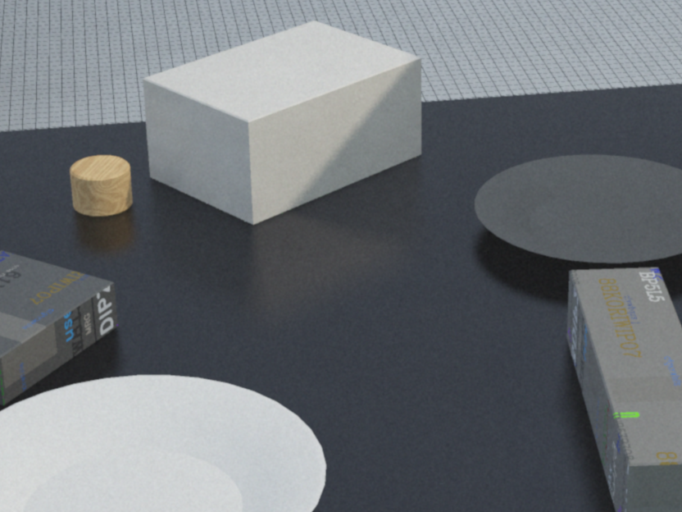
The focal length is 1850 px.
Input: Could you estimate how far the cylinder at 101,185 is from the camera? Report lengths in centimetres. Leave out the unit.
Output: 109.9
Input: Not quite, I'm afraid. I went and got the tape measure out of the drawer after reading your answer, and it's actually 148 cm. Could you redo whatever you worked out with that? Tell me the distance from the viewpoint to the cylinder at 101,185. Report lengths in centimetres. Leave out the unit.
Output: 148
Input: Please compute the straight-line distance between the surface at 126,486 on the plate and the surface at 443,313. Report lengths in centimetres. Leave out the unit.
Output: 30.3
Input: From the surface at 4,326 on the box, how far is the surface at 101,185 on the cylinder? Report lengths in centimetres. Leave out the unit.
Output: 24.7
